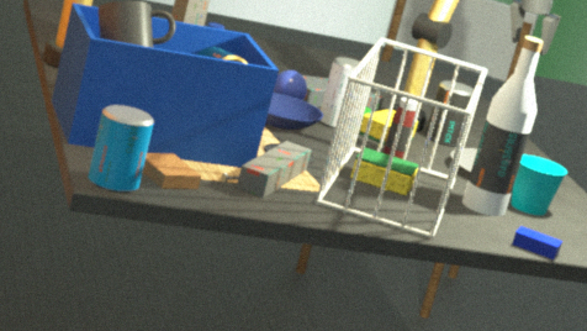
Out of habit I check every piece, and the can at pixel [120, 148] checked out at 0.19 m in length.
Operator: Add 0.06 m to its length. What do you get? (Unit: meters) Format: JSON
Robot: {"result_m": 0.25}
